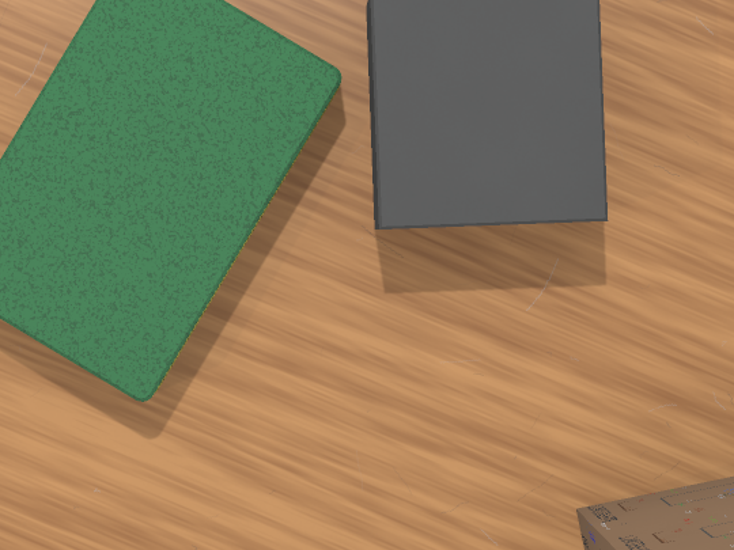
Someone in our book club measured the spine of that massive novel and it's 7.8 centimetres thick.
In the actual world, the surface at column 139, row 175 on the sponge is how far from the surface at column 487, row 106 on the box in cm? about 9.8 centimetres
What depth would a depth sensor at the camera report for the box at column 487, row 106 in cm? about 56.8 centimetres
